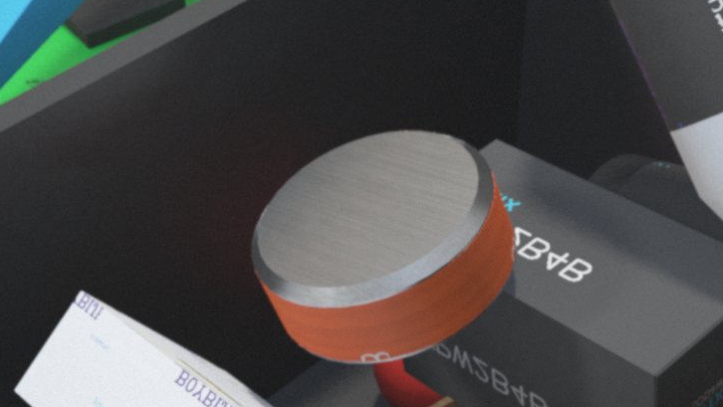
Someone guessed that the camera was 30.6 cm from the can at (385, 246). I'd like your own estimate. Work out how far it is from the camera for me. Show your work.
Actual size ≈ 8.2 cm
Endpoints: (272, 304), (498, 190)
Size in pixels = sqrt((498 - 272)^2 + (304 - 190)^2) = 253 px
Focal length ≈ 1320 px
Distance = focal length * actual size / size in pixels = 1320 * 8.2 / 253 = 42.8 cm
